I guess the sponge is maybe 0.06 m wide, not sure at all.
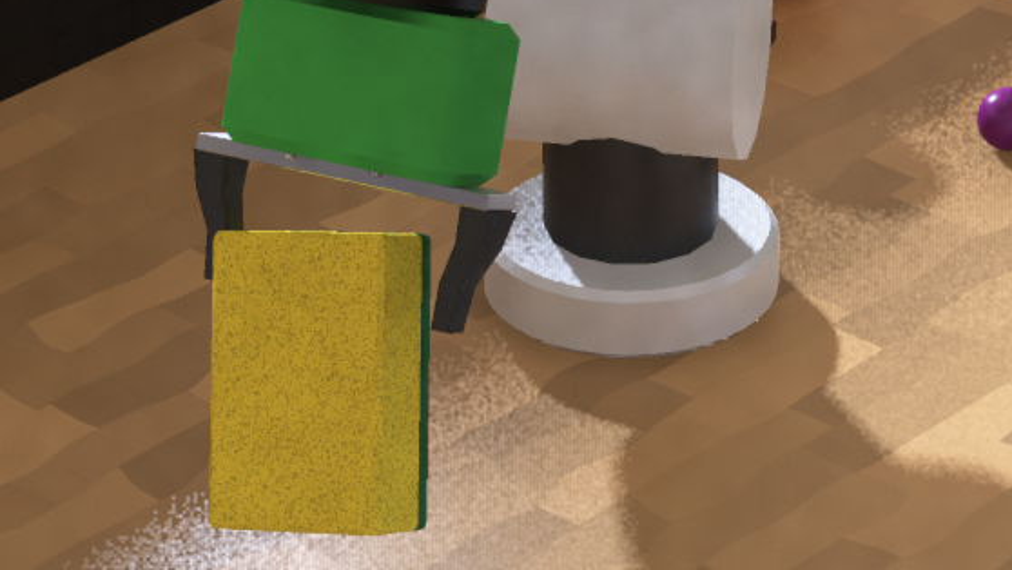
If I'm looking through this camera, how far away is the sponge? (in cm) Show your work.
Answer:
Actual span ≈ 7.7 cm
Edges: (211, 381), (428, 384)
Span in the image = sqrt((428 - 211)^2 + (384 - 381)^2) = 217 px
Focal length ≈ 5120 px
Distance = focal length * actual span / span in the image = 5120 * 7.7 / 217 = 181.7 cm
